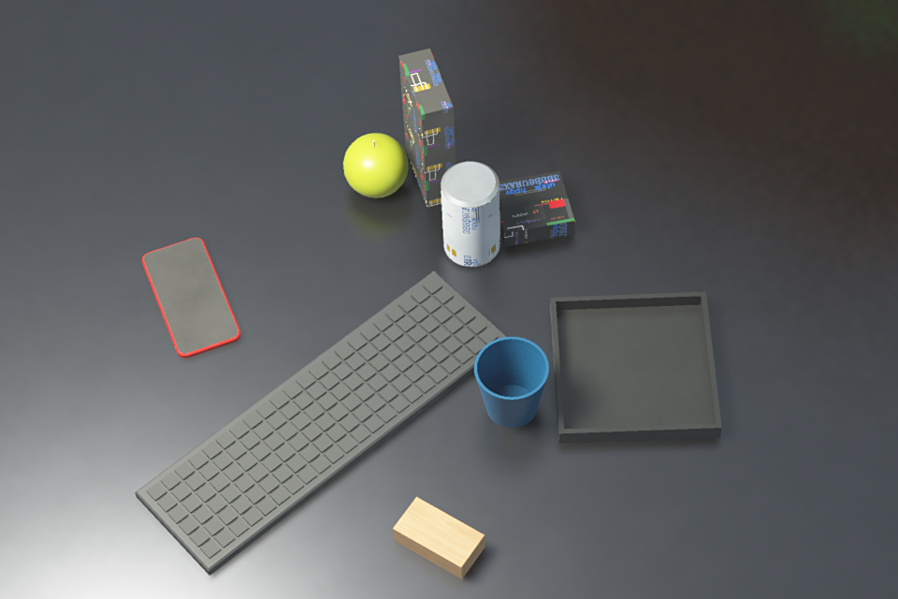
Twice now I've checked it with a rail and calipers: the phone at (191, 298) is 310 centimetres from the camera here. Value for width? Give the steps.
Distance from the camera = 310.0 cm (given)
Edges: (160, 309), (221, 285)
Apparent size = √((221 − 160)² + (309 − 285)²) = 66 px
Focal length ≈ 2080 px
True size = distance from the camera × apparent size ÷ focal length = 310.0 × 66 ÷ 2080 = 9.8 cm
